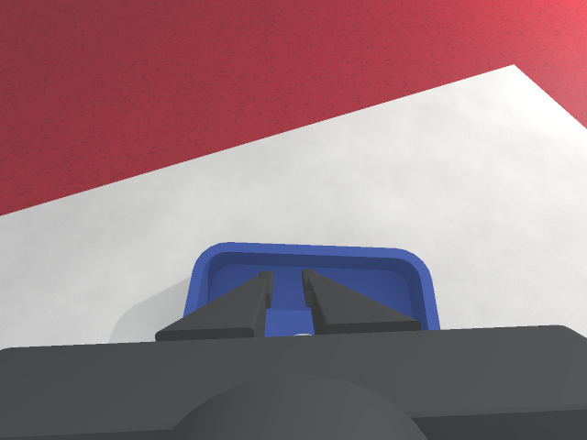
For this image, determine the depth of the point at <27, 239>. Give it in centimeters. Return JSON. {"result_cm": 20.6}
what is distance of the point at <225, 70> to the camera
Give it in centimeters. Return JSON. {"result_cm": 28.5}
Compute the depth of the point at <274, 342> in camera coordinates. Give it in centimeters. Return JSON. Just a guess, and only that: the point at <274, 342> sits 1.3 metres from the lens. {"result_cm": 7.8}
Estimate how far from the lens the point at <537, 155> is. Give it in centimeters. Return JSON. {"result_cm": 23.4}
